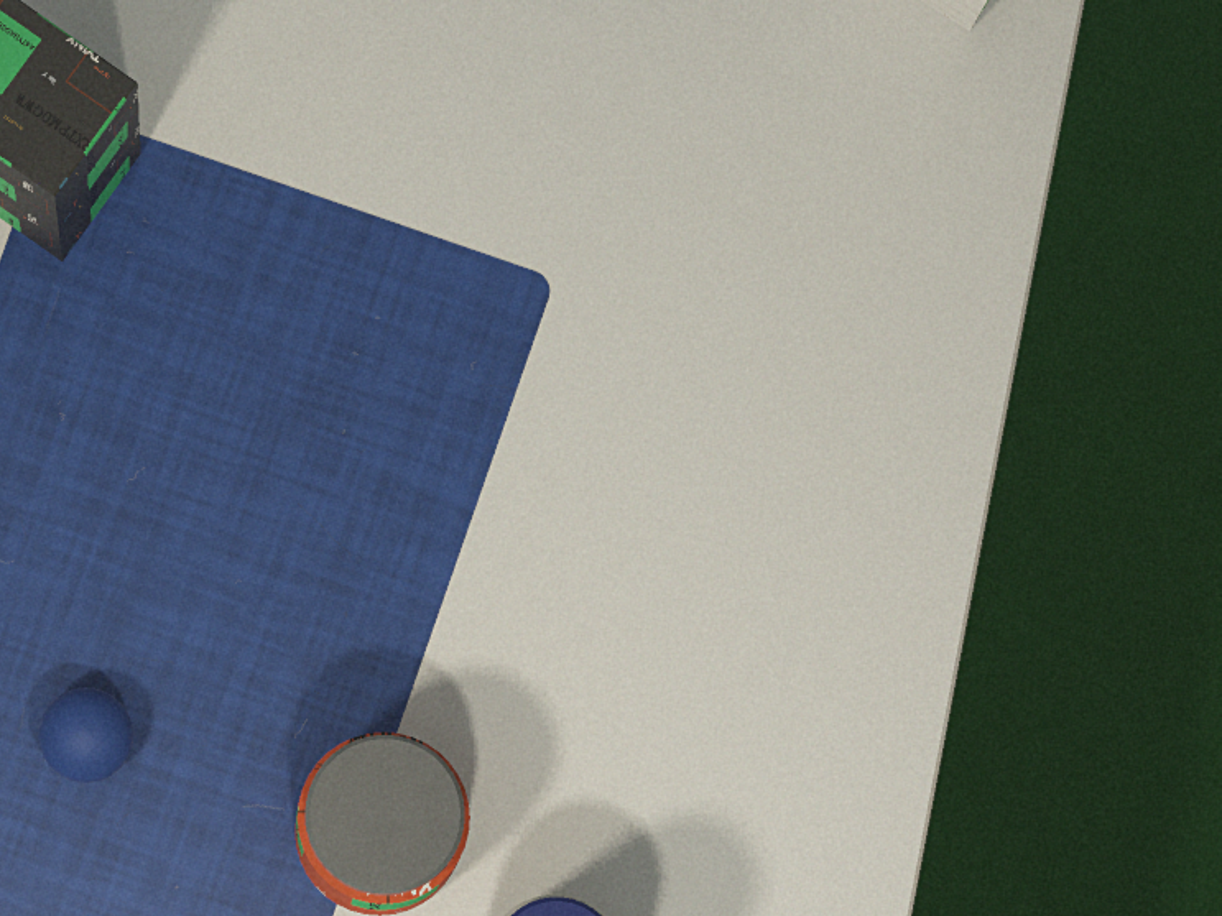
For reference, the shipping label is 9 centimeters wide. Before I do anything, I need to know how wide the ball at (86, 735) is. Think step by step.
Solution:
Depth ≈ 276.4 cm
Edge pixels: (38, 735), (132, 735)
Span in the image = 132 − 38 = 94 px
Focal length ≈ 6180 px
Actual span = depth × span in the image ÷ focal length = 276.4 × 94 ÷ 6180 = 4.2 cm
